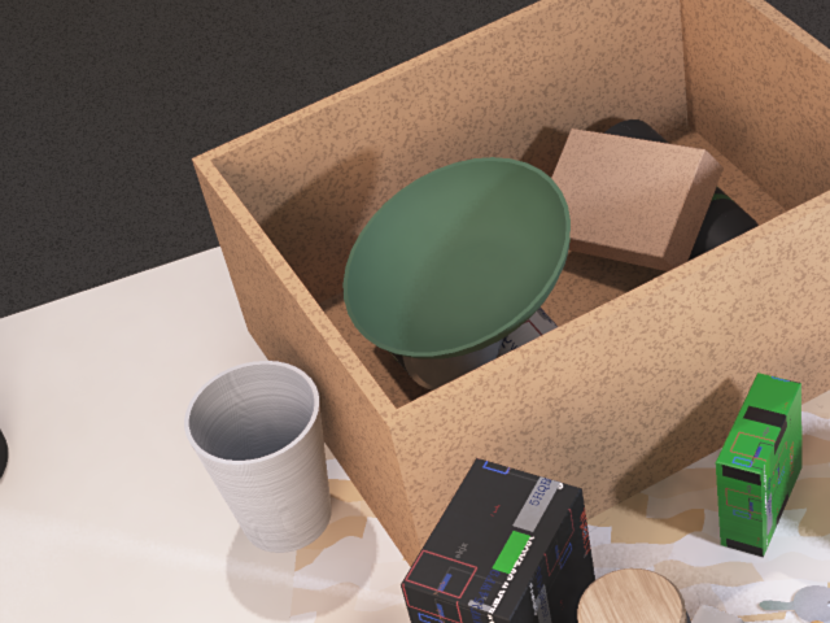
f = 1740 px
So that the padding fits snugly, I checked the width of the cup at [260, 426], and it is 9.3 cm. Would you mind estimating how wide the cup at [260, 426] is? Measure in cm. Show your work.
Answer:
Actual size: about 9.3 cm (your figure)
Answer: 9.3 cm
